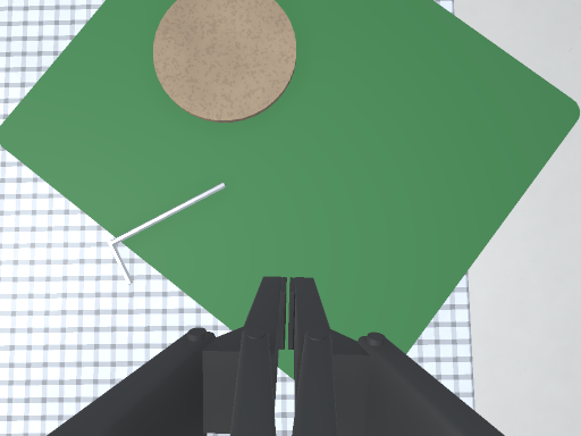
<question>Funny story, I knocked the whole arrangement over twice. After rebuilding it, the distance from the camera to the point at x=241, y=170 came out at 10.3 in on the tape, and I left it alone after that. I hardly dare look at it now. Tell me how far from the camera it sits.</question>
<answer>10.3 in</answer>
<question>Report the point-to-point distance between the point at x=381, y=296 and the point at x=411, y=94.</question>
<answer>Roughly 6.1 in</answer>
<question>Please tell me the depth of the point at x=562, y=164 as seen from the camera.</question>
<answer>Roughly 40.8 in</answer>
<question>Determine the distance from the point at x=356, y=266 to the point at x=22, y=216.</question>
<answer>Roughly 10.2 in</answer>
